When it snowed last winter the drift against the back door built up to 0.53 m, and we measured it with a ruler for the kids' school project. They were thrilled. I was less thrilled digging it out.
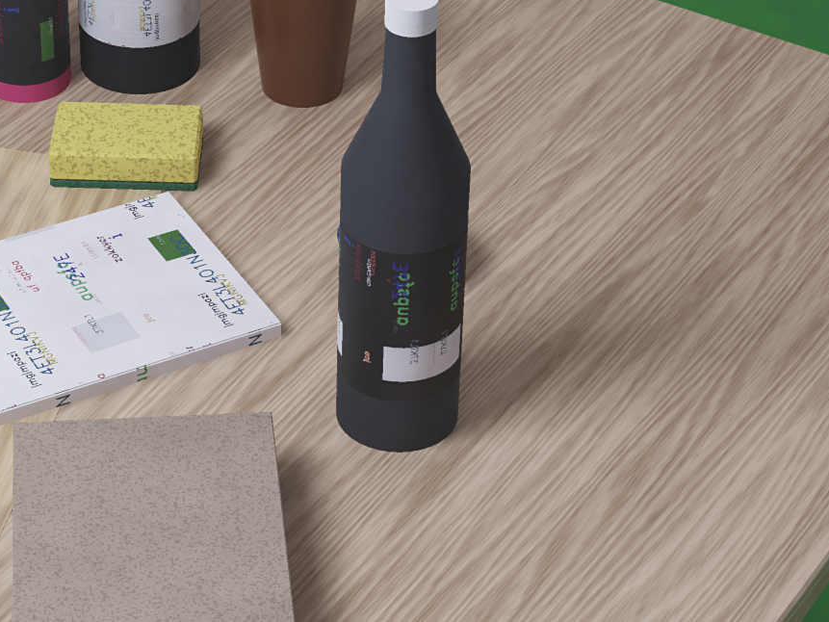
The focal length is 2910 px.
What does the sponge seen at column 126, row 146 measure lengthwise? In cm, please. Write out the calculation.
Depth: about 199.3 cm
Edges: (50, 144), (201, 148)
Size in the image = sqrt((201 - 50)^2 + (148 - 144)^2) = 151 px
True size = depth * size in the image / focal length = 199.3 * 151 / 2910 = 10.3 cm
